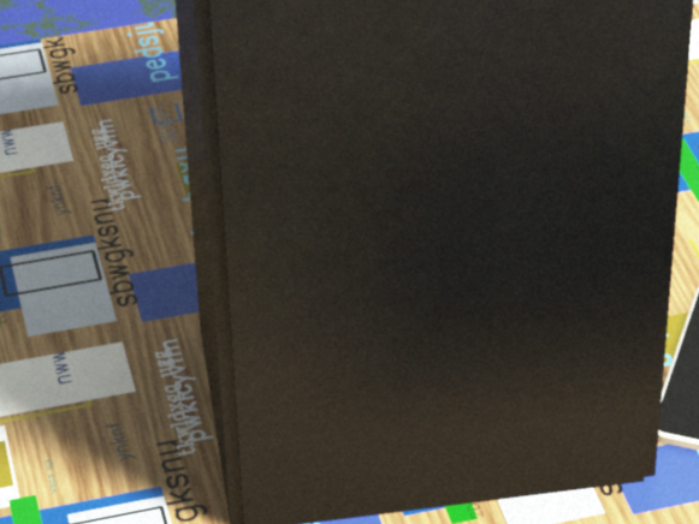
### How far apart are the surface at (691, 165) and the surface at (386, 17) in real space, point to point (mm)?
526 millimeters

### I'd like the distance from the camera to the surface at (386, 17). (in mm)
1184 millimeters

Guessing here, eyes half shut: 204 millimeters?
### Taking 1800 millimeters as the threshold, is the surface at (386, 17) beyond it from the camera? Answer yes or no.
no

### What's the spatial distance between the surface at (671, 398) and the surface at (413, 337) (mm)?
221 millimeters

